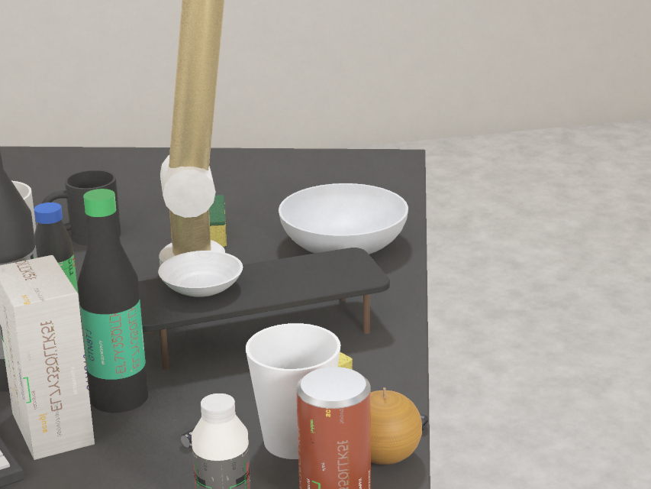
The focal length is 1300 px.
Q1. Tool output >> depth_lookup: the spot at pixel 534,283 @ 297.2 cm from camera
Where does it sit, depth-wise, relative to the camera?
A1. 297.2 cm

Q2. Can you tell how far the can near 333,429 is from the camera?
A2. 104.2 cm

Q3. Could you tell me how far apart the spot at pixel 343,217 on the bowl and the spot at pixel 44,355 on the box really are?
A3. 55.5 cm

